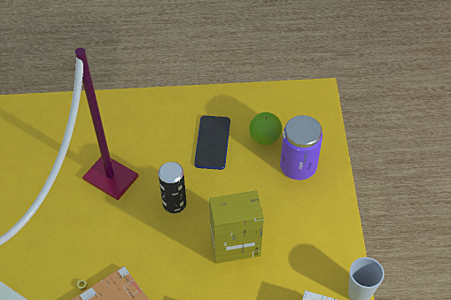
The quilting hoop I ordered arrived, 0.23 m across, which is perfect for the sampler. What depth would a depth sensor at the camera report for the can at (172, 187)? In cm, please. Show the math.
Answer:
Physical size: about 5.2 cm
Opposite edges: (160, 189), (185, 185)
Apparent size = sqrt((185 - 160)^2 + (189 - 185)^2) = 25 px
Focal length: about 760 px
Depth = focal length * physical size / apparent size = 760 * 5.2 / 25 = 158.1 cm
